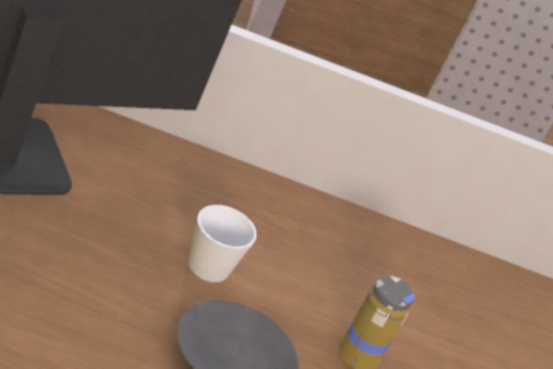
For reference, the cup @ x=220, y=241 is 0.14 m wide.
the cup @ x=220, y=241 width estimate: 0.14 m
